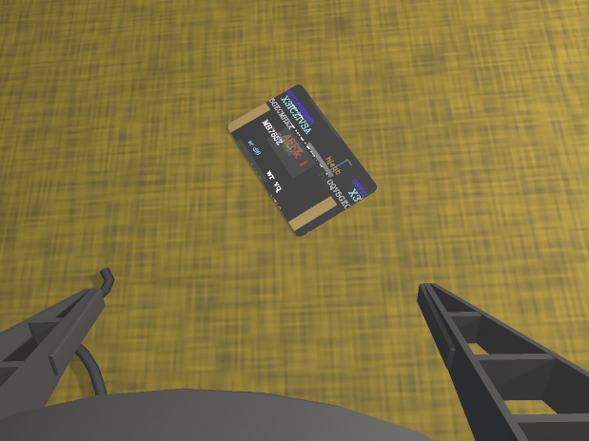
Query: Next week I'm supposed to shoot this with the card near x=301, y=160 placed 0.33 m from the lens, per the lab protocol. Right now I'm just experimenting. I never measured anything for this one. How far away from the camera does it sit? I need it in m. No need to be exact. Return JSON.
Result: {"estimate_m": 0.25}
